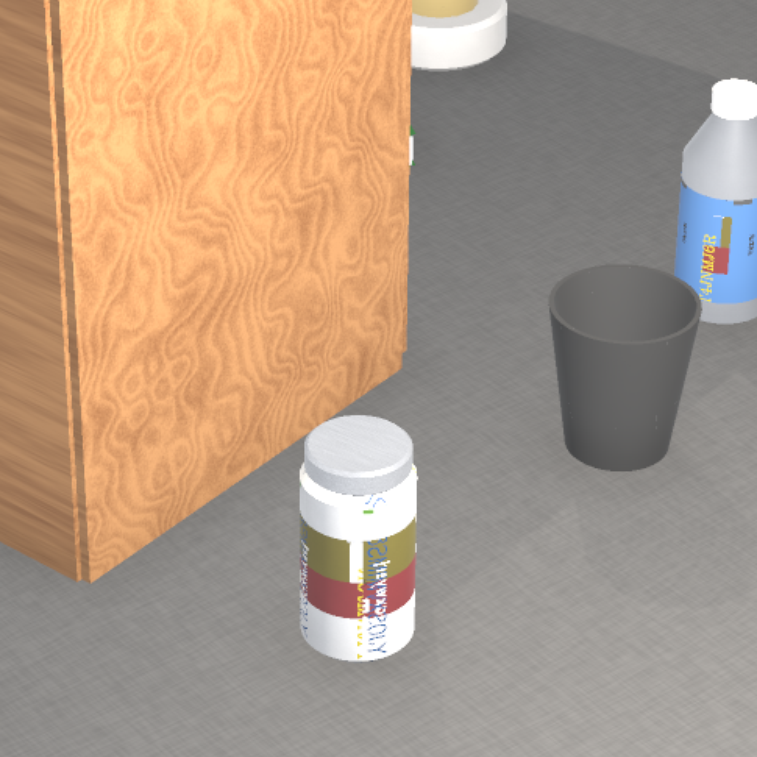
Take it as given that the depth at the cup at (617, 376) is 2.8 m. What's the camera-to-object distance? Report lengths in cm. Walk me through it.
Distance from the camera = 280.0 cm, as given
There's nothing to calculate: the depth is 280.0 cm.
